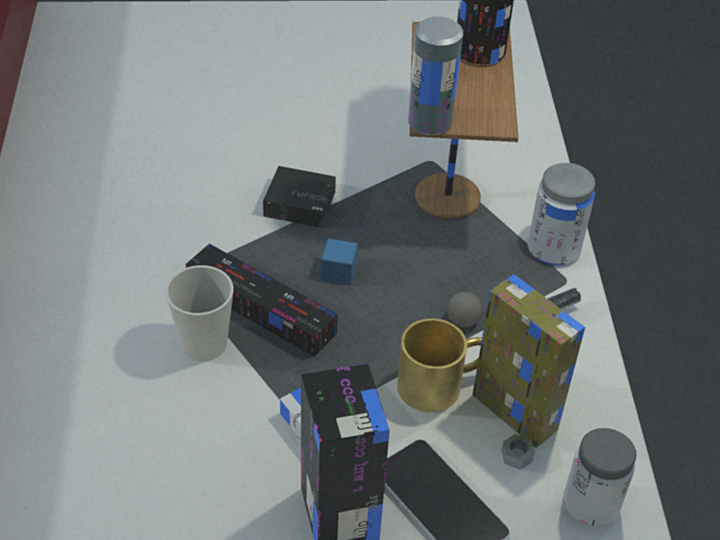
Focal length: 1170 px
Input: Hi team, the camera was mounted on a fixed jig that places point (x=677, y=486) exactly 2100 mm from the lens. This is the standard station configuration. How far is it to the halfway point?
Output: 1050 mm
